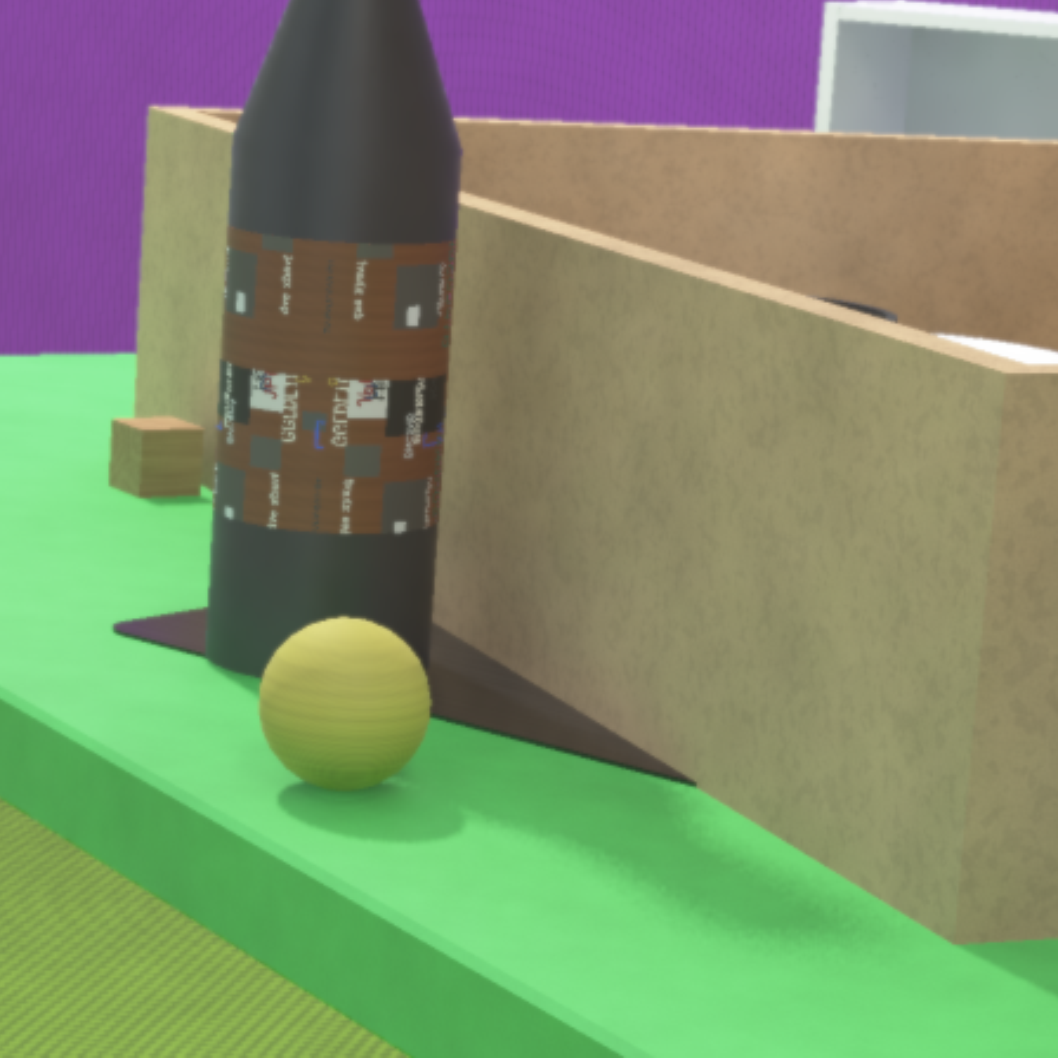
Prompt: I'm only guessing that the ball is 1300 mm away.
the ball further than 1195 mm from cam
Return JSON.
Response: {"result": false}

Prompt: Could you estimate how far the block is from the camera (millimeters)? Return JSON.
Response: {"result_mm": 1188}

